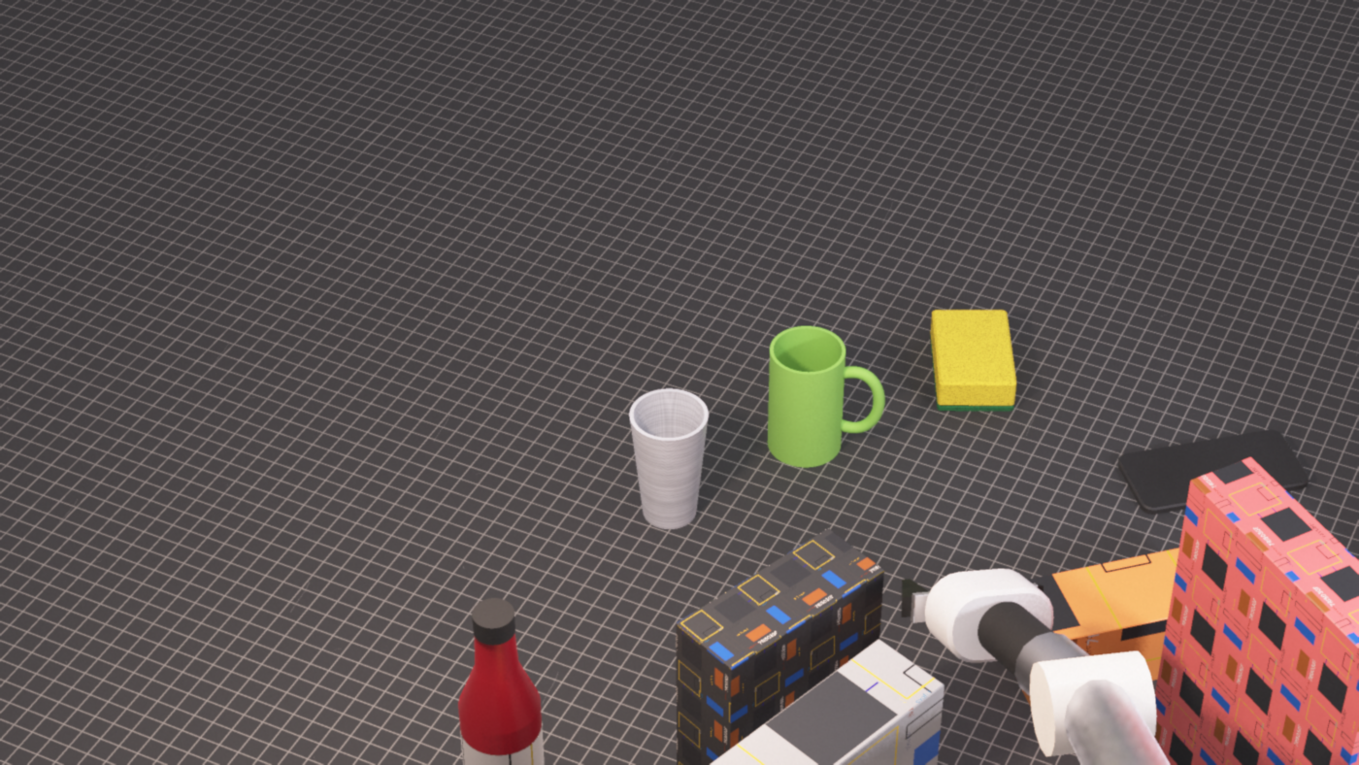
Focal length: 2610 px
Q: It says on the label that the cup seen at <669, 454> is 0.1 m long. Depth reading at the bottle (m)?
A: roughly 1.55 m
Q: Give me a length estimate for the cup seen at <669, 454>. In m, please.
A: 0.1 m
